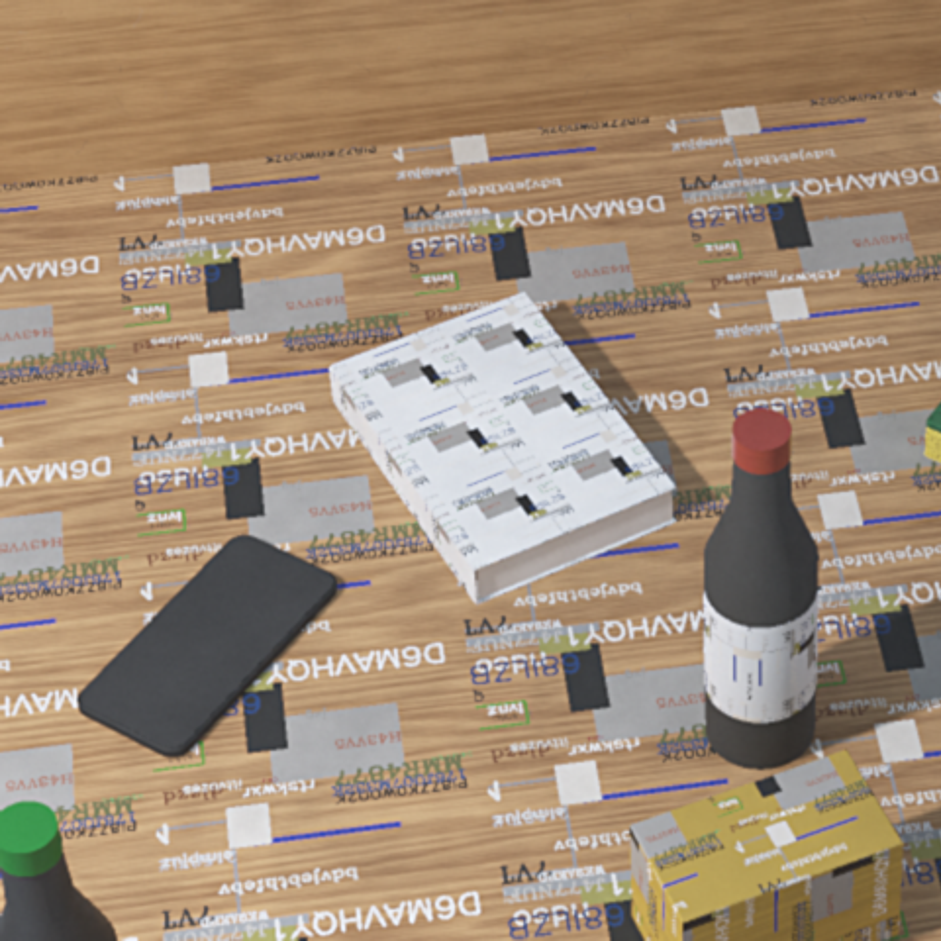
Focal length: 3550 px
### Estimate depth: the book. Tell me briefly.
About 2.04 meters from the camera.

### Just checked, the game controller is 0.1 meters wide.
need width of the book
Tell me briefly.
It measures about 0.14 meters.

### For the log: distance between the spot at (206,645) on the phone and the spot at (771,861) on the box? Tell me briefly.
0.38 meters or so.

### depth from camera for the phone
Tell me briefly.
That's 1.96 meters.

